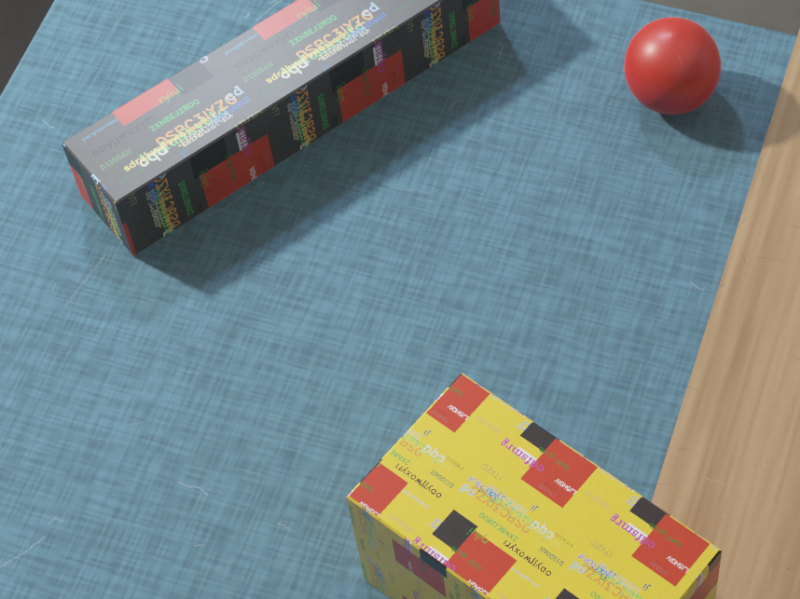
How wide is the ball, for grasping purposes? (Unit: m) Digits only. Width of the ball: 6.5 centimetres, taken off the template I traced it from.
0.065
